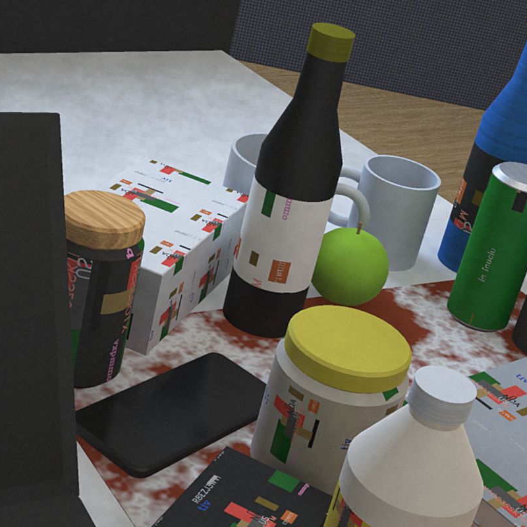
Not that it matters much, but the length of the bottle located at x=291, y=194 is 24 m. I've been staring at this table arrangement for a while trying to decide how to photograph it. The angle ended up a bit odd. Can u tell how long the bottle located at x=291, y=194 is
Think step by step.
24 m can't be right, so I'll go by the picture.
Depth ≈ 82.9 cm
Edge pixels: (256, 335), (334, 24)
Span in the image = √((334 - 256)² + (335 - 24)²) = 321 px
Focal length ≈ 1160 px
Physical span = depth × span in the image / focal length = 82.9 × 321 / 1160 = 22.9 cm
